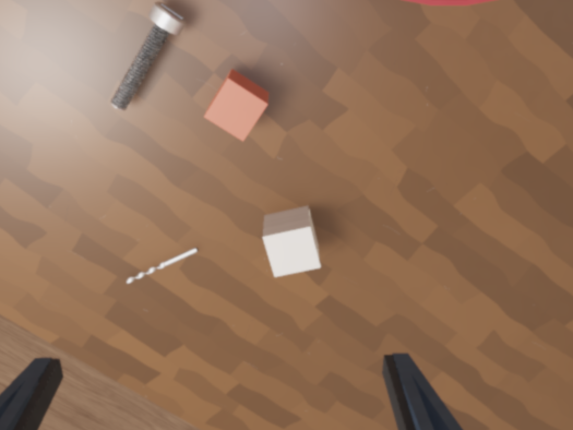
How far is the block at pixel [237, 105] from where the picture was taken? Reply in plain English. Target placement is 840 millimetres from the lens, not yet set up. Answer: The distance between the lens and the block at pixel [237, 105] is 355 millimetres.
